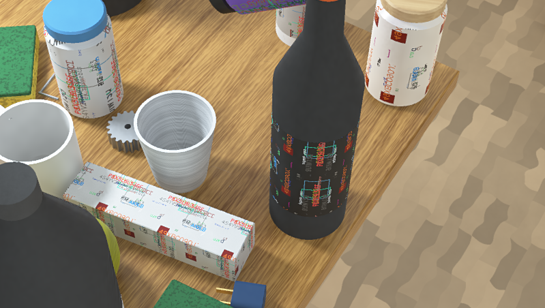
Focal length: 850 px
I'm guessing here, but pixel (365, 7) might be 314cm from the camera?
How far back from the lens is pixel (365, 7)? About 239cm.
